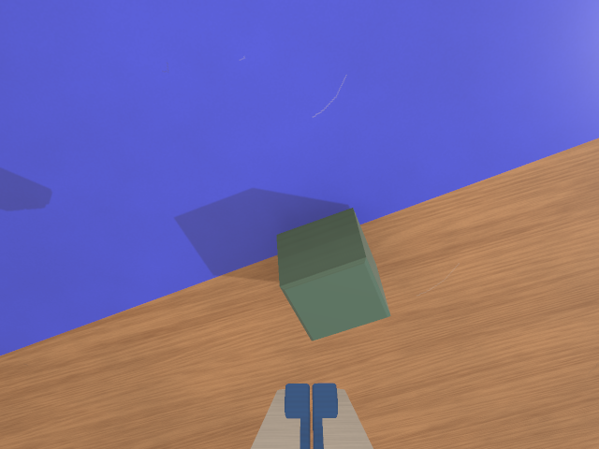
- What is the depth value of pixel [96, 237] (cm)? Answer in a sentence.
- I'd estimate 20.1 cm.
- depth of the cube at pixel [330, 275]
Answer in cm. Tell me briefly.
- Around 17.8 cm.
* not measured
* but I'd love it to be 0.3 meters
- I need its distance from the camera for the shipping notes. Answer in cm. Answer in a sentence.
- I'd say 17.8 cm.
